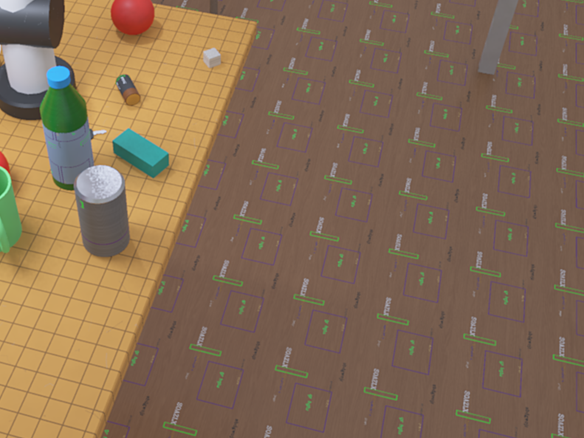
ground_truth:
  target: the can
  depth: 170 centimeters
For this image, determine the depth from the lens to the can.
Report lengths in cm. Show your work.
Distance: about 170.0 cm, as given
So the depth is 170.0 cm.
